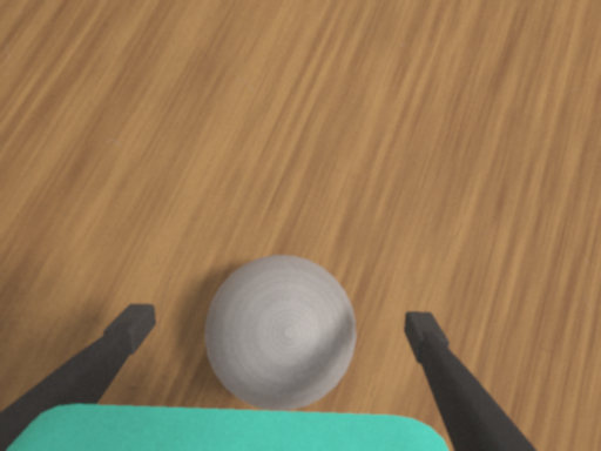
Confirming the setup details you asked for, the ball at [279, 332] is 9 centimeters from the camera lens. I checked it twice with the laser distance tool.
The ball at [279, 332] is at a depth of 9 centimeters.
